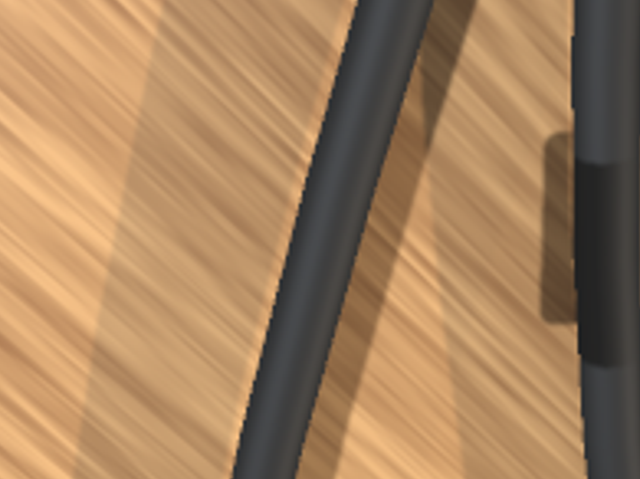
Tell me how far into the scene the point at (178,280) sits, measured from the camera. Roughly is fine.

18cm.

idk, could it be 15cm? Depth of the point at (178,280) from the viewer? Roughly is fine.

18cm.

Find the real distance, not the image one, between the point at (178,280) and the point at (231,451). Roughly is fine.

2cm.

